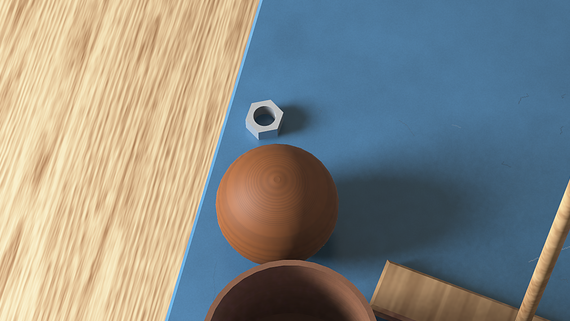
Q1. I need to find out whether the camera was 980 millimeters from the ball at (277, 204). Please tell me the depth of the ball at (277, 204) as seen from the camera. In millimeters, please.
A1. 820

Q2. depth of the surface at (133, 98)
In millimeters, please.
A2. 1830

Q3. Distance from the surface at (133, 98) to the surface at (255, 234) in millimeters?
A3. 1023

